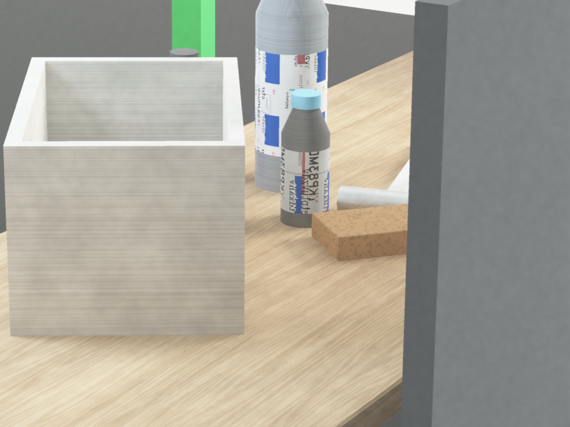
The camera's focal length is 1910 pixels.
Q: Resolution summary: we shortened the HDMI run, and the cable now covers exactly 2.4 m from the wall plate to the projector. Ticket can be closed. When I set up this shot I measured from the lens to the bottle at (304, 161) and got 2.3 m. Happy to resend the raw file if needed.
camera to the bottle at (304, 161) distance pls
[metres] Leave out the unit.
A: 2.3
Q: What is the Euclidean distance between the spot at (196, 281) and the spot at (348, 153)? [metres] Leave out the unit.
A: 0.7
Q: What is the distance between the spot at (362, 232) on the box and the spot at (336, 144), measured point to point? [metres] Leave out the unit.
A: 0.5
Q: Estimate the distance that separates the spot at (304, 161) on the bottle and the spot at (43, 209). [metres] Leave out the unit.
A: 0.4
